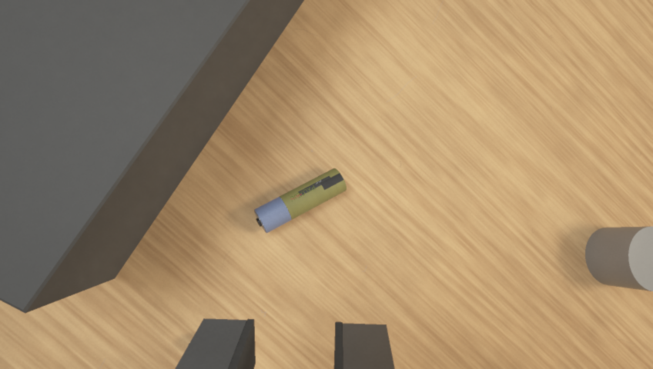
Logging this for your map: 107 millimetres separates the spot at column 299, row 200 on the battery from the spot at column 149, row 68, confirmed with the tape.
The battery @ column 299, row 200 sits 219 millimetres from the camera.
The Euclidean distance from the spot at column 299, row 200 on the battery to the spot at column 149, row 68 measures 107 millimetres.
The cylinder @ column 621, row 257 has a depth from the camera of 245 millimetres.
